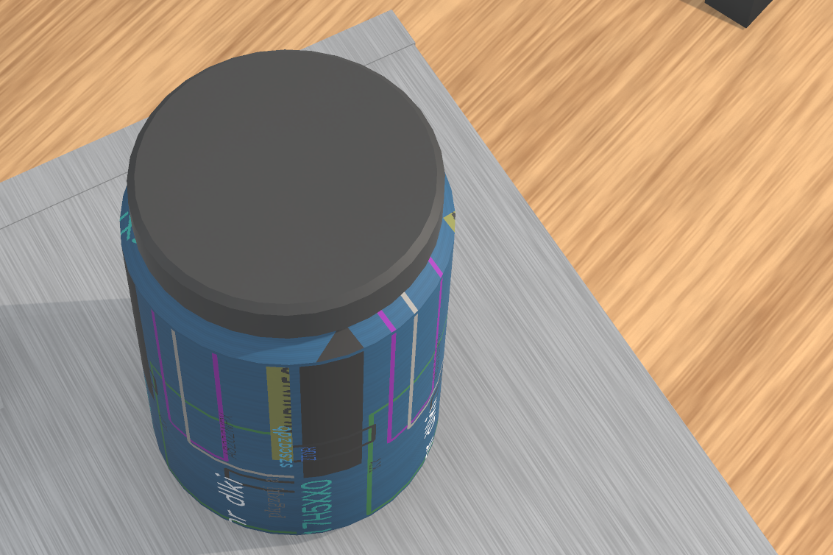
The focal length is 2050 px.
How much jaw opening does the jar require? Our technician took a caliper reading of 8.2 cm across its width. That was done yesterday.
No need to estimate: it's 8.2 cm.

